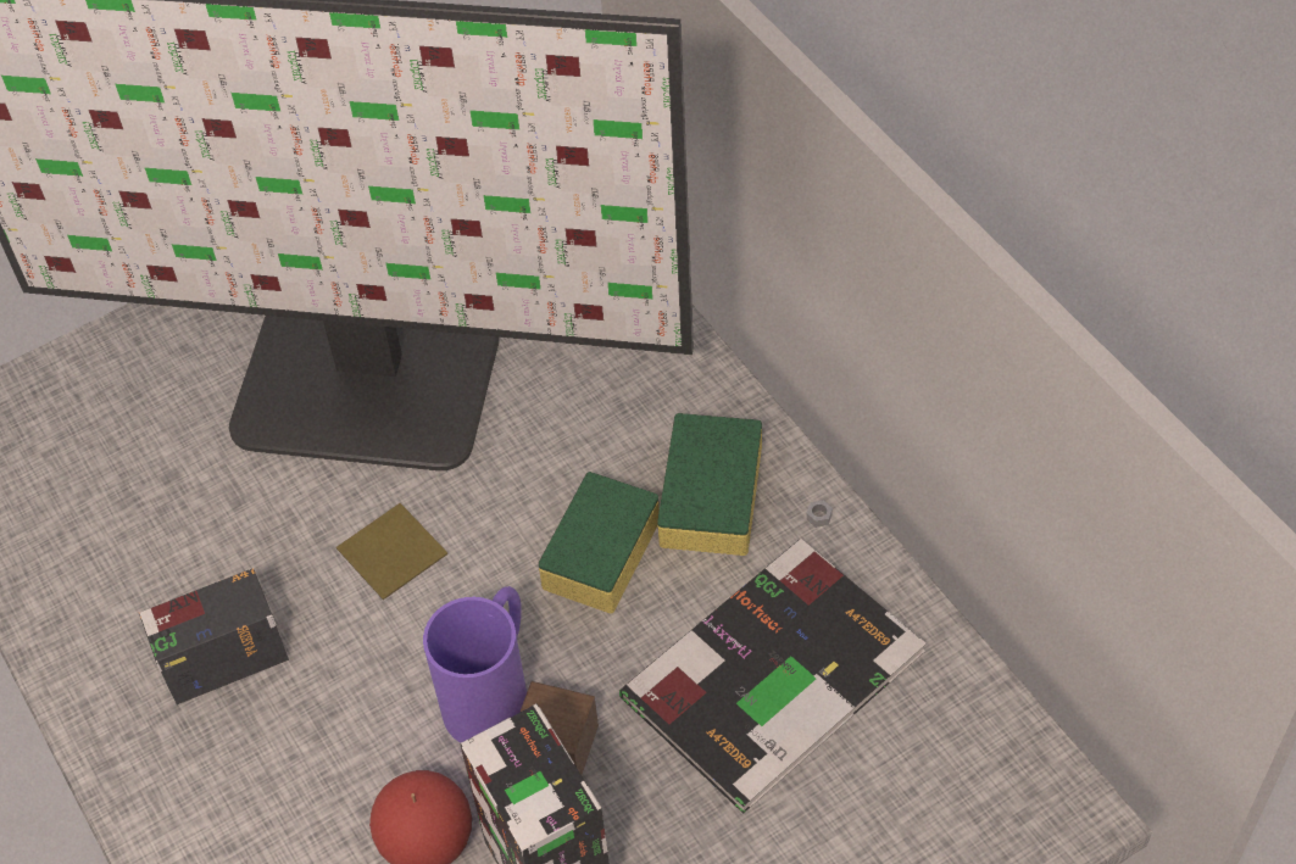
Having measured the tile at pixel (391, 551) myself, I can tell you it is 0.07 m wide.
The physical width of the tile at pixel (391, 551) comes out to 0.07 m.
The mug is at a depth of 1.67 m.
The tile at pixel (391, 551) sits 1.78 m from the camera.
